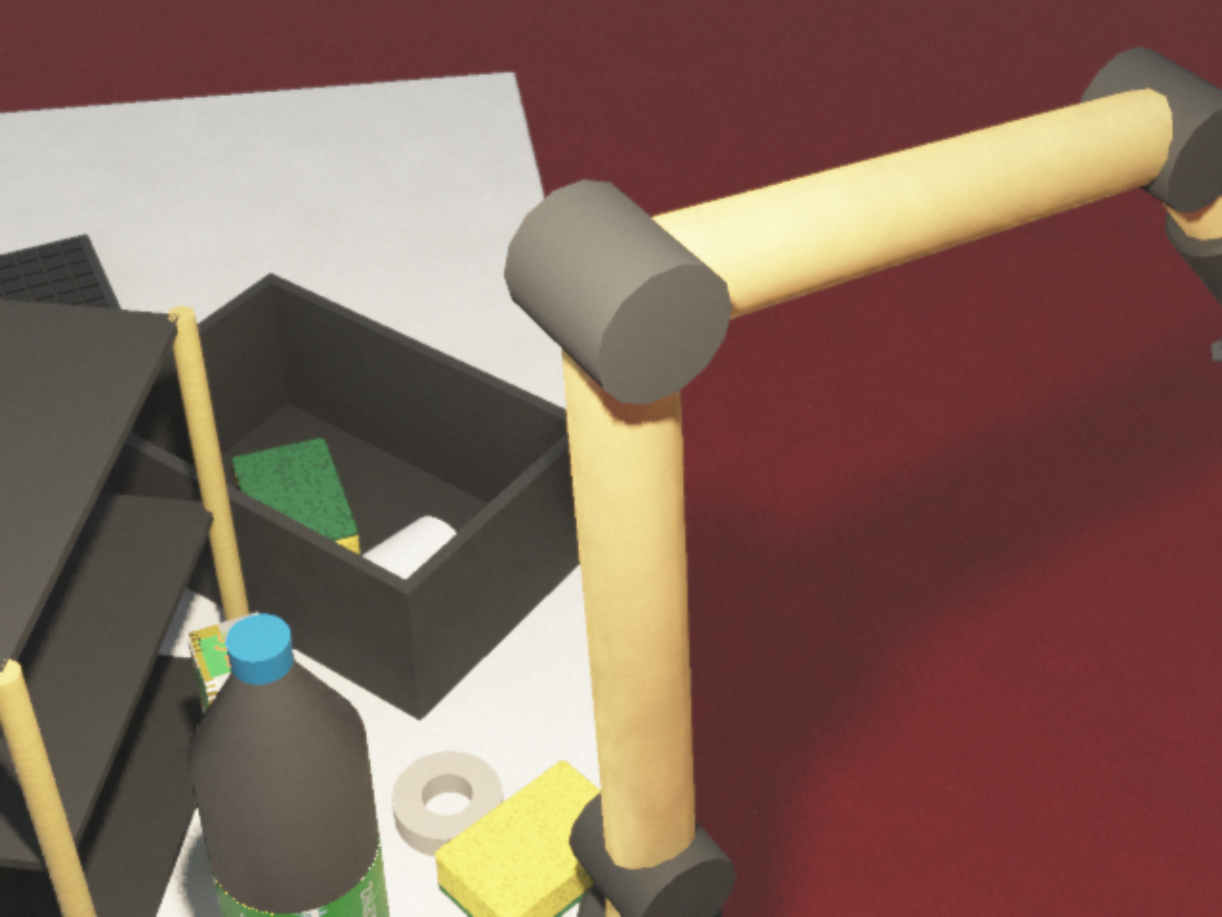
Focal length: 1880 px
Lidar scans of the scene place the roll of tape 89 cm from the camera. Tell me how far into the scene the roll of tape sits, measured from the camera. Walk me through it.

Depth ≈ 89.0 cm (from the question)
Answer: 89.0 cm
